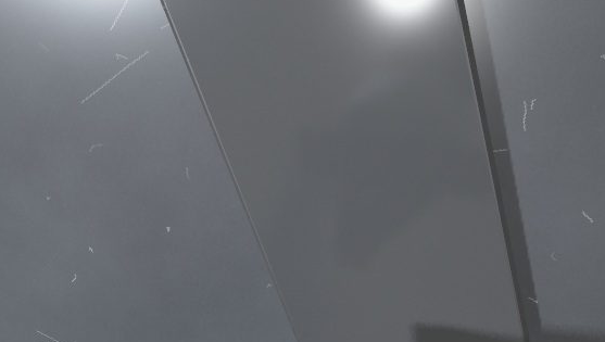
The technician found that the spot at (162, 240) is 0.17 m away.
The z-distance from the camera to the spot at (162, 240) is 0.17 m.
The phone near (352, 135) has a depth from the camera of 0.13 m.
